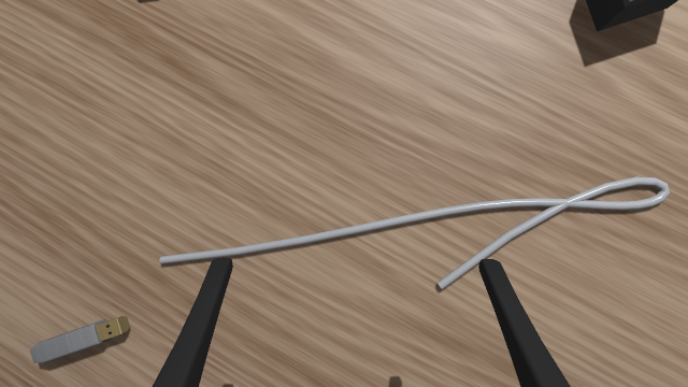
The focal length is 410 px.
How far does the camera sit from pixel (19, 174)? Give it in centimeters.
22
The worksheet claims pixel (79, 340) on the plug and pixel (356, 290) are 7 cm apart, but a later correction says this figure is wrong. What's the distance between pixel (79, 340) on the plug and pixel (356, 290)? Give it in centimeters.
14
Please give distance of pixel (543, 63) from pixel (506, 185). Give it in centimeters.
6
